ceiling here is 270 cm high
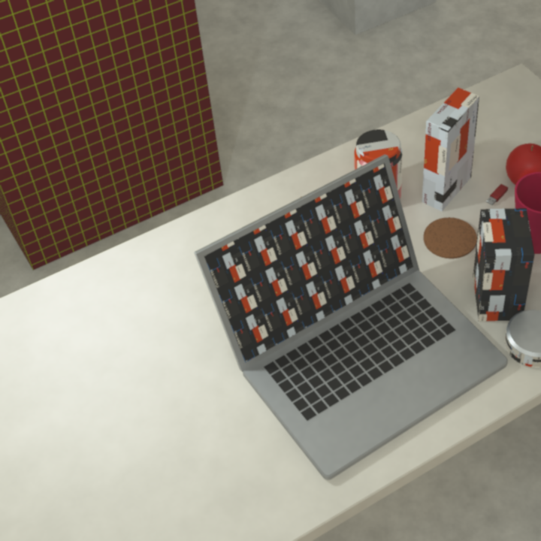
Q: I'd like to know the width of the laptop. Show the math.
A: Distance ≈ 152.1 cm
Edges: (244, 376), (420, 272)
Apparent span = sqrt((420 - 244)^2 + (376 - 272)^2) = 204 px
Focal length ≈ 1030 px
Actual span = distance * apparent span / focal length = 152.1 * 204 / 1030 = 30.1 cm
